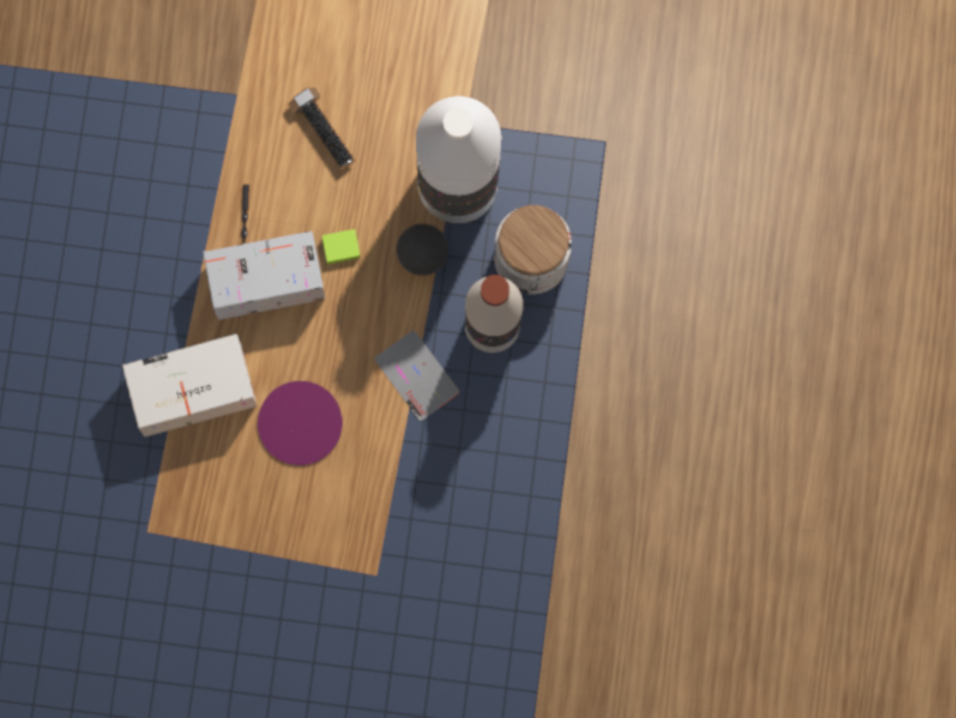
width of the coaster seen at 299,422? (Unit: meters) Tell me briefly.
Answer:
Approximately 0.09 m.
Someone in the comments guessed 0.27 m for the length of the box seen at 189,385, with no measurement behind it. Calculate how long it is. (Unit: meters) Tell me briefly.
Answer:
Somewhere around 0.13 m.
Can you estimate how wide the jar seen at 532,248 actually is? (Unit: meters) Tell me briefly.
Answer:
Somewhere near 0.08 m.
